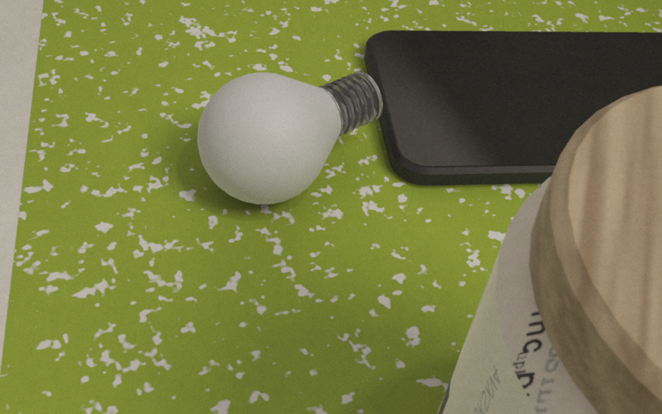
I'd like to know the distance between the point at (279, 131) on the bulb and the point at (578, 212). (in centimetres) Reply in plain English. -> 13 cm or so.
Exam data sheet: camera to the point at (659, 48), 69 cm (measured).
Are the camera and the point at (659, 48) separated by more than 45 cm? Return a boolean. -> True
